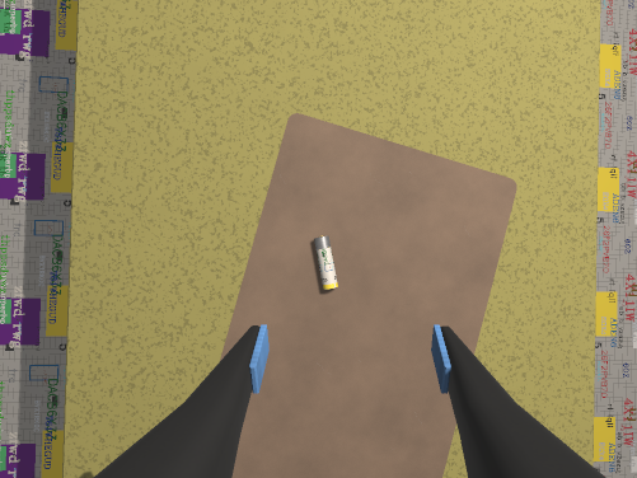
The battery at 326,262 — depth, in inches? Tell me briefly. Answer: The depth is 17.5 inches.
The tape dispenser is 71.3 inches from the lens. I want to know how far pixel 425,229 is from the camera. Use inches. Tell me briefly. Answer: Roughly 18.3 inches from the viewpoint.
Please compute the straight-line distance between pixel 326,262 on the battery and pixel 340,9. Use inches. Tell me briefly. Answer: About 9.8 inches apart.
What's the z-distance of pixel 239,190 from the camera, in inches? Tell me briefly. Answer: It's 17.9 inches away.
